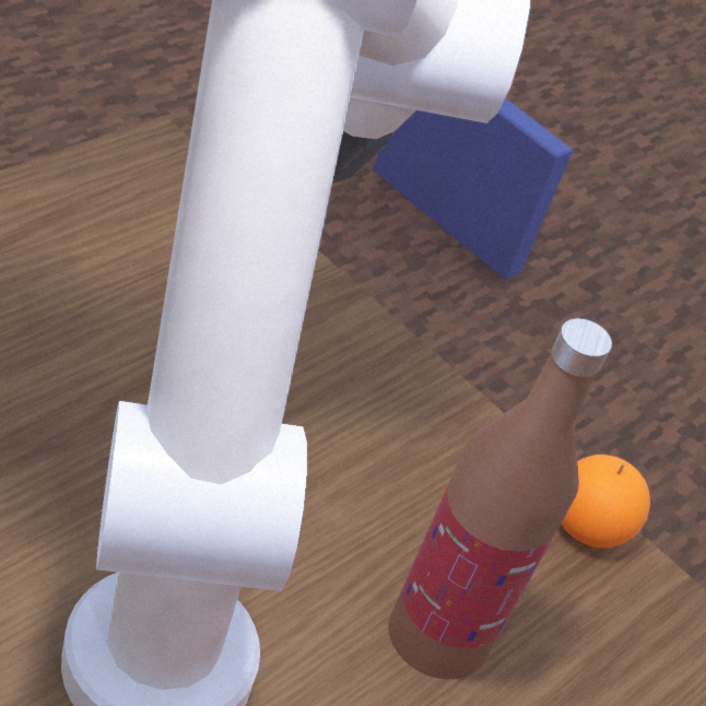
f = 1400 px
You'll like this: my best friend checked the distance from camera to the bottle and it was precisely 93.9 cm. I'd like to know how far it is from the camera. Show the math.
Distance ≈ 93.9 cm (as stated)
Answer: 93.9 cm
